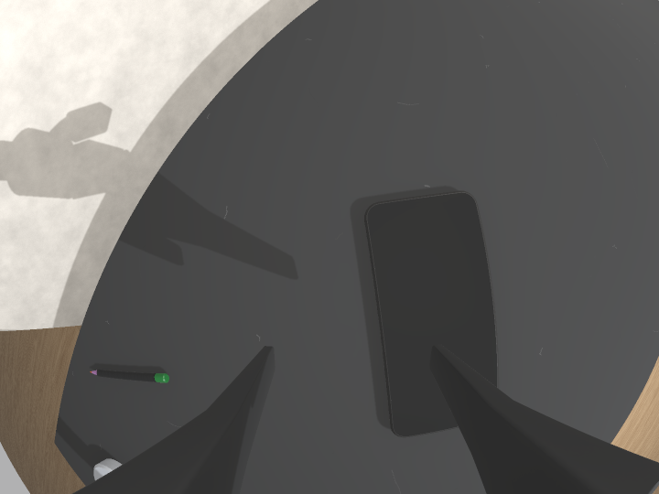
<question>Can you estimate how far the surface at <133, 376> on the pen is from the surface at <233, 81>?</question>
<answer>approx. 27.7 centimetres</answer>
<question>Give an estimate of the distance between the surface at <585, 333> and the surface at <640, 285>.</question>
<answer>approx. 8.7 centimetres</answer>
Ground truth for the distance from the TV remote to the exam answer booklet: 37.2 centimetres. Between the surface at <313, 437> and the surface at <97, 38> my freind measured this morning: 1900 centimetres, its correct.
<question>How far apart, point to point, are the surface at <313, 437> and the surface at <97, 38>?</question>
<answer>About 52.4 centimetres, going by the photo. Is 1900 centimetres a typo?</answer>
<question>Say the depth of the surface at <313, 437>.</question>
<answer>approx. 17 centimetres</answer>
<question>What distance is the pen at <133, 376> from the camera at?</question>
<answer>approx. 18.8 centimetres</answer>
